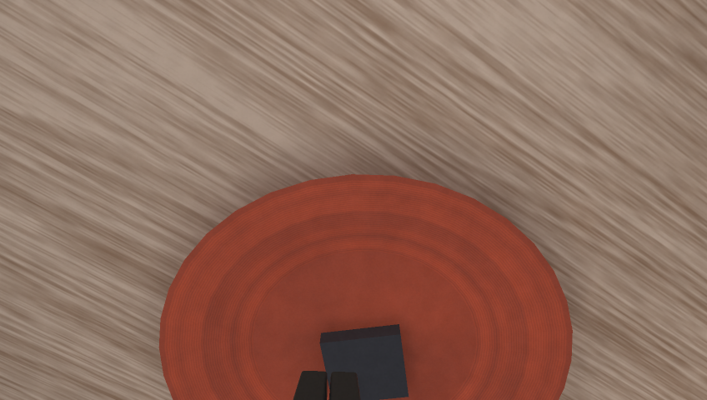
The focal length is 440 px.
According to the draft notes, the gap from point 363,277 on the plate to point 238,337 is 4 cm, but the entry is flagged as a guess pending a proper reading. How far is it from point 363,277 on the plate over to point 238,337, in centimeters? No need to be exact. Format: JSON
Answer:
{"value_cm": 9}
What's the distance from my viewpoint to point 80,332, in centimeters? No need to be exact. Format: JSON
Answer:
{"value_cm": 28}
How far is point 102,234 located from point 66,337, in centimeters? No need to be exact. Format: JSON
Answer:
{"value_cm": 8}
